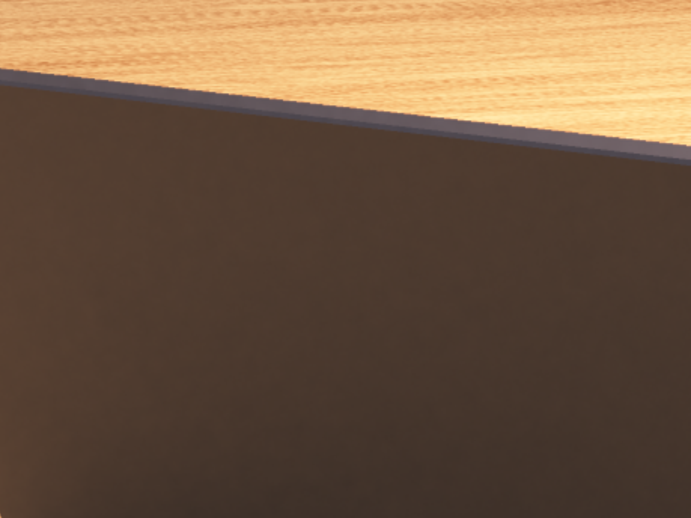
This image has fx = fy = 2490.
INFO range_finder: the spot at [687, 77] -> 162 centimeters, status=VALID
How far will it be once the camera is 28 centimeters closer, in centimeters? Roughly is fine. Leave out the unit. 134
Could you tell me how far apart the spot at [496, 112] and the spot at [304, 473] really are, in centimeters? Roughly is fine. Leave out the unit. 86
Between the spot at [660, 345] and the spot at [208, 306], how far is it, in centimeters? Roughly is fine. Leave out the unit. 13
